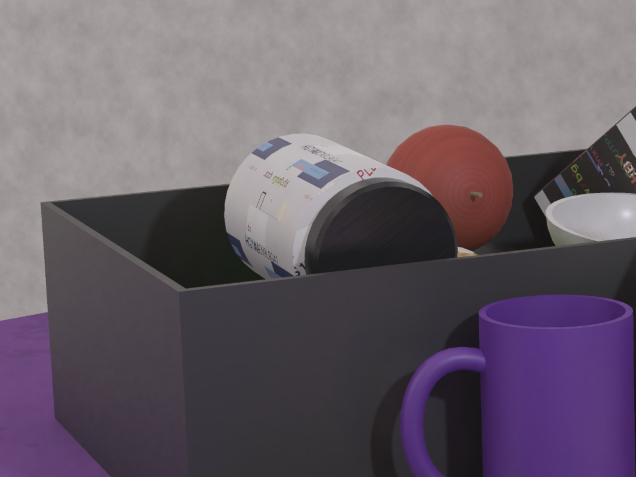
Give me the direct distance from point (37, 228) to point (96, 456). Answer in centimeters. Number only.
325.8
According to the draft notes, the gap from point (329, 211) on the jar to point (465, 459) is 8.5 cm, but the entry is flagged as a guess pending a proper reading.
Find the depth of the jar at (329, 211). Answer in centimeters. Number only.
92.2
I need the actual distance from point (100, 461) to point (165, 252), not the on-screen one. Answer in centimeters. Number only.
14.4
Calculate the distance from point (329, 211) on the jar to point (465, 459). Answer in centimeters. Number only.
12.8
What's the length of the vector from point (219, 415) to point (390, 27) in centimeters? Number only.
297.2
